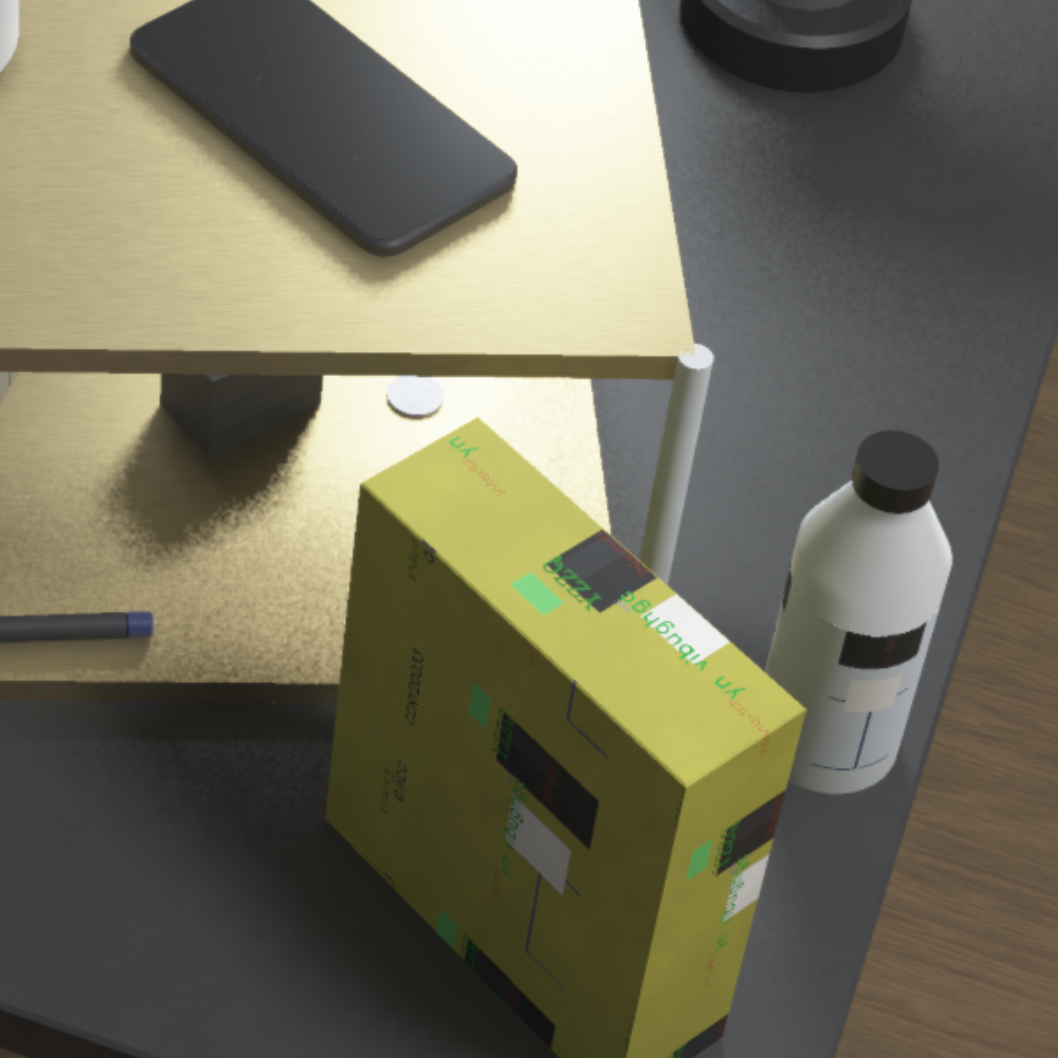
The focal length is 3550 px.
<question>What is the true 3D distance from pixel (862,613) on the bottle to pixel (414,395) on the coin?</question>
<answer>0.27 metres</answer>
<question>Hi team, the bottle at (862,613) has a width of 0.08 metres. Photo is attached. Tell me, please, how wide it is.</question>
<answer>0.08 metres</answer>
